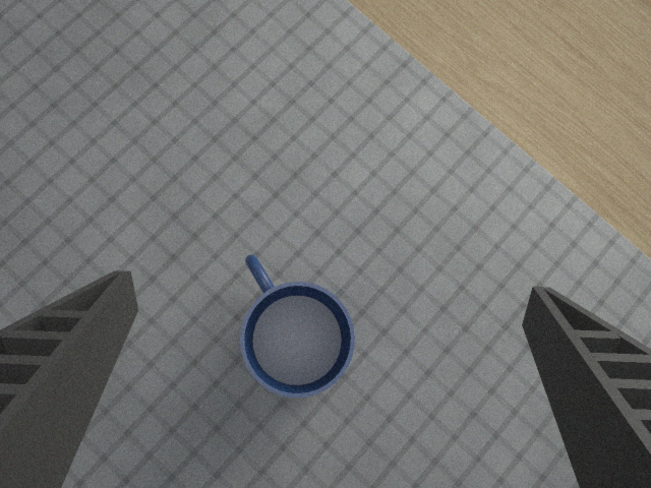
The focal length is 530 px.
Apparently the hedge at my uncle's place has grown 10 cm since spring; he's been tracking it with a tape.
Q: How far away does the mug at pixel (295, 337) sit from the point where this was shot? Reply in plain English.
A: The mug at pixel (295, 337) sits 46 cm from the camera.
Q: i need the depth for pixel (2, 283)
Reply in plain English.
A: The depth at pixel (2, 283) is 46 cm.
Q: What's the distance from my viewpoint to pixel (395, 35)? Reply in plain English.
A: The depth at pixel (395, 35) is 134 cm.
